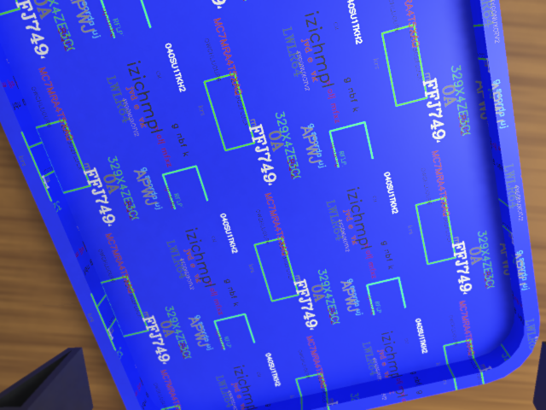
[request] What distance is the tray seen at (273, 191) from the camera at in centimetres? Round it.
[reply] 21
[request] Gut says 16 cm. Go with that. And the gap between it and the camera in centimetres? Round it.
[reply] 21
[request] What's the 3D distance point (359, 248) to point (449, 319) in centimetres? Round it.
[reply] 5
